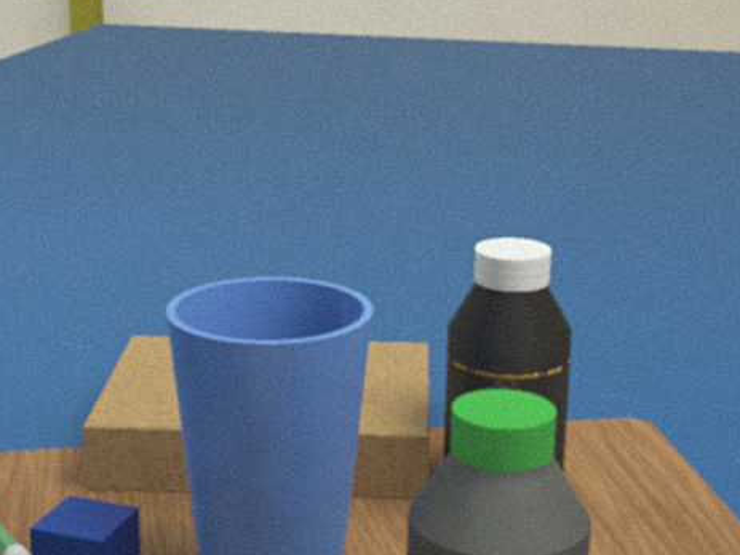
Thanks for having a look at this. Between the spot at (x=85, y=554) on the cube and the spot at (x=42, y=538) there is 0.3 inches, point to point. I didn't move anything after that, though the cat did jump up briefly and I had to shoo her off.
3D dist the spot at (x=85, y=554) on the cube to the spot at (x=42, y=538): 0.3 inches
